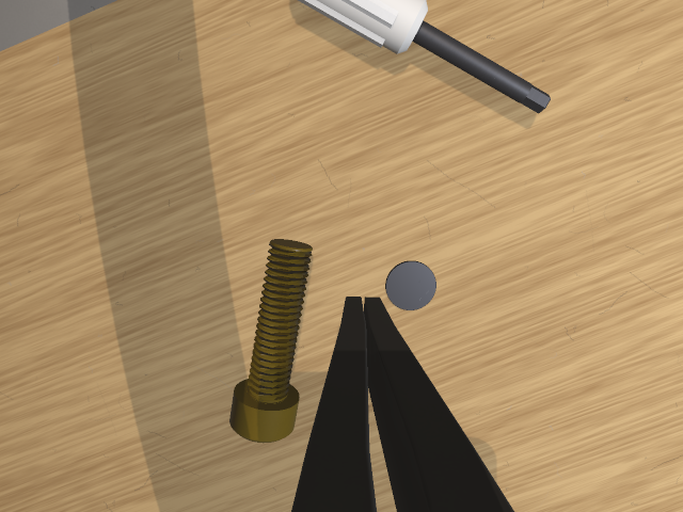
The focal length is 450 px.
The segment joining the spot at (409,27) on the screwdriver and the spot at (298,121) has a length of 6 centimetres.
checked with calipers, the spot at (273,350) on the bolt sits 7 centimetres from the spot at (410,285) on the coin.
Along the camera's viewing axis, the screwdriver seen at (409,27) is 17 centimetres out.
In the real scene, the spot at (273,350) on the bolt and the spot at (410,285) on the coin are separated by 7 centimetres, point to point.
